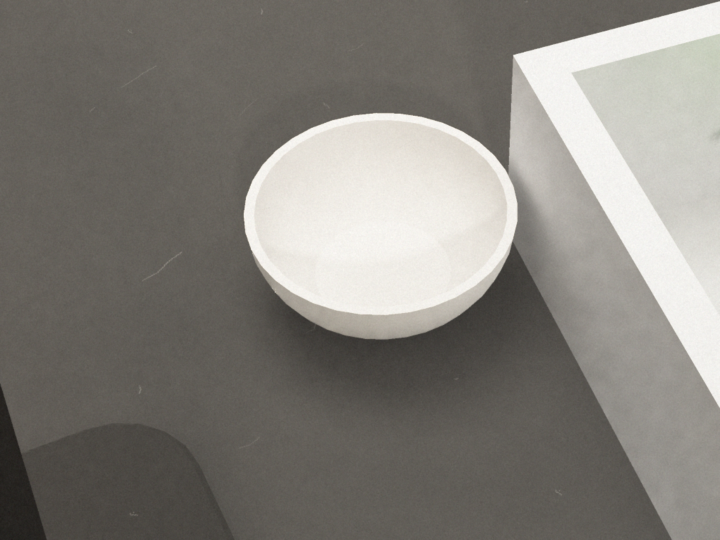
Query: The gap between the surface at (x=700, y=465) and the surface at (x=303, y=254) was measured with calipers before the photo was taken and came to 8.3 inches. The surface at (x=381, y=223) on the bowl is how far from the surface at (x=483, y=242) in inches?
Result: 2 inches.
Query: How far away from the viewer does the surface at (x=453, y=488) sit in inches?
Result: 27.8 inches.
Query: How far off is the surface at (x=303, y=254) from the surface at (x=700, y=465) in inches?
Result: 8.3 inches.
